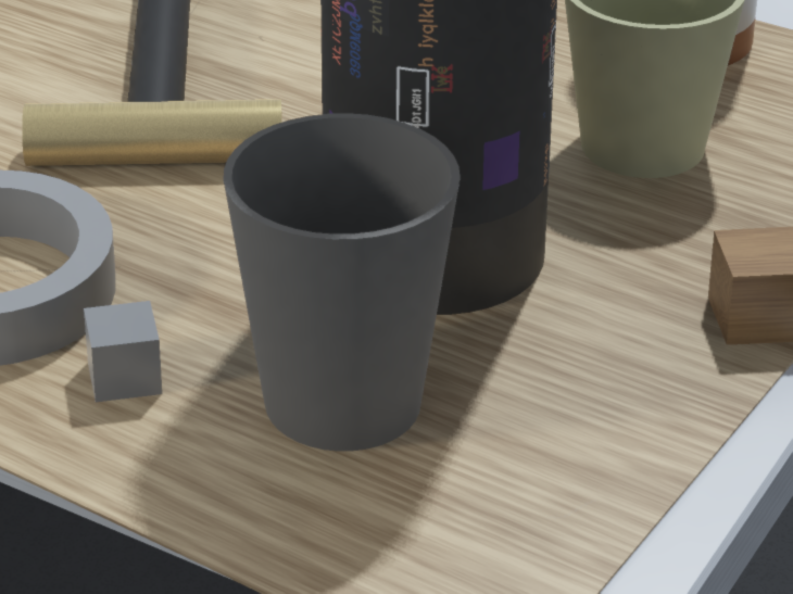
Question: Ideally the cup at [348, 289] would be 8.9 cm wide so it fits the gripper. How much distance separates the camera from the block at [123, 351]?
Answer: 83.8 cm

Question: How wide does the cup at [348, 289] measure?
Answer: 6.9 cm

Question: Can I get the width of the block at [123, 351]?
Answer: 2.7 cm

